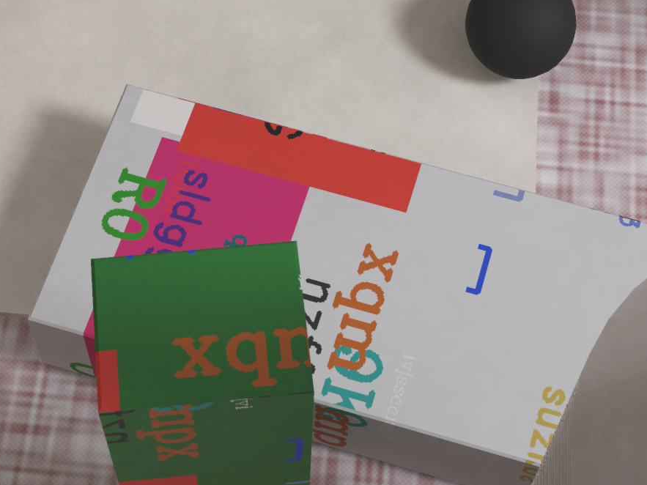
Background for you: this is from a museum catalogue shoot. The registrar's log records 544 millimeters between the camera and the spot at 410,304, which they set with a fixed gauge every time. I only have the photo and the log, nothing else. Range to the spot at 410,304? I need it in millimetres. The range from the camera to the spot at 410,304 is 544 millimeters.
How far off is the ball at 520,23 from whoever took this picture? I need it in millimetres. The depth at the ball at 520,23 is 599 millimeters.
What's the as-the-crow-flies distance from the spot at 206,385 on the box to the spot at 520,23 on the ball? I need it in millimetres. The segment joining the spot at 206,385 on the box and the spot at 520,23 on the ball has a length of 290 millimeters.
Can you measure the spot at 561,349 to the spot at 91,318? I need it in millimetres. A straight line from the spot at 561,349 to the spot at 91,318 would be 161 millimeters long.
